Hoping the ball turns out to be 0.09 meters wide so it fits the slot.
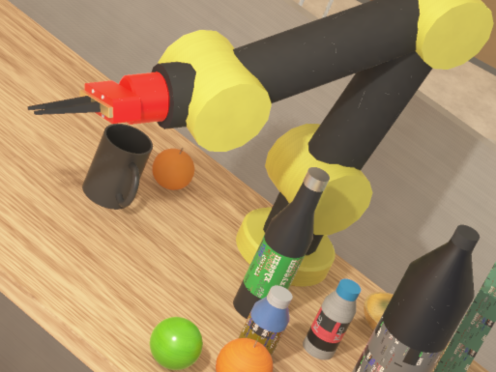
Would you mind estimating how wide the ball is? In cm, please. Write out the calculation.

Distance from the camera ≈ 228.7 cm
Edge pixels: (157, 362), (194, 325)
Span in the image = √((194 − 157)² + (362 − 325)²) = 52 px
Focal length ≈ 1850 px
Physical span = distance from the camera × span in the image / focal length = 228.7 × 52 / 1850 = 6.4 cm
